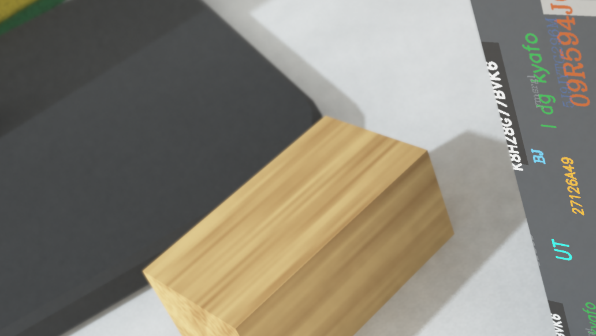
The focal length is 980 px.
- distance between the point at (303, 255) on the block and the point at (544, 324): 4.8 centimetres
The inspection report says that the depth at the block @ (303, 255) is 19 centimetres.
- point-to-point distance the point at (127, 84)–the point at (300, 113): 7.1 centimetres
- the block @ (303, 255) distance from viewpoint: 19 centimetres
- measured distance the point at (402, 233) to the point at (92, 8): 19.6 centimetres
